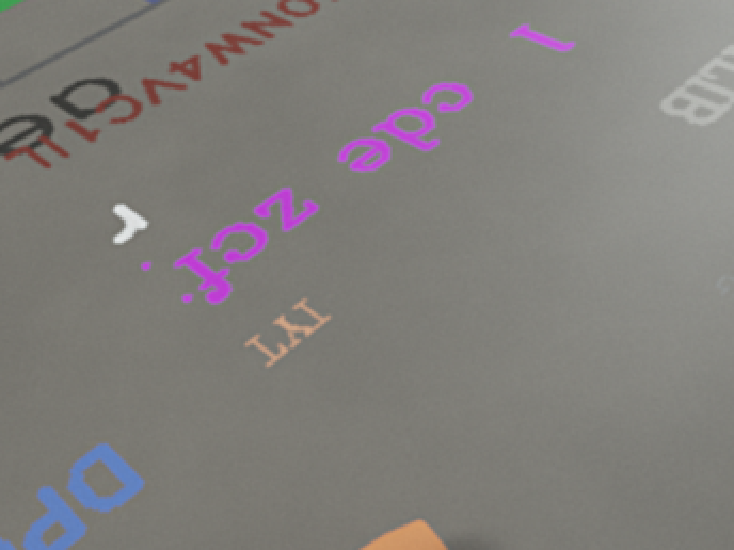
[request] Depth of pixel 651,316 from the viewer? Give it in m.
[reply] 0.168
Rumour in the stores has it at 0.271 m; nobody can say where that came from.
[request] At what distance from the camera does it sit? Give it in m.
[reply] 0.168
